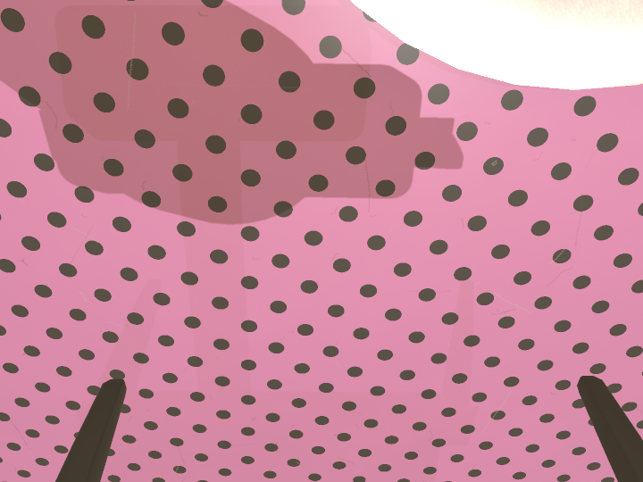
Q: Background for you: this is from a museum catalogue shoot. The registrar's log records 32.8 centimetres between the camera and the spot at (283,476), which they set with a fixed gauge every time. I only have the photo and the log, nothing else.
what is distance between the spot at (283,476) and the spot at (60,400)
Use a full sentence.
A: A straight line from the spot at (283,476) to the spot at (60,400) would be 12.8 centimetres long.
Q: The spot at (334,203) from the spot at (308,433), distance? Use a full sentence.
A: The vector from the spot at (334,203) to the spot at (308,433) has a length of 14.3 centimetres.
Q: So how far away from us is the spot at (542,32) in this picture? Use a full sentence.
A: The spot at (542,32) sits 17.2 centimetres from the camera.
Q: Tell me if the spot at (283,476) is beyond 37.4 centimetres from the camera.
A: no
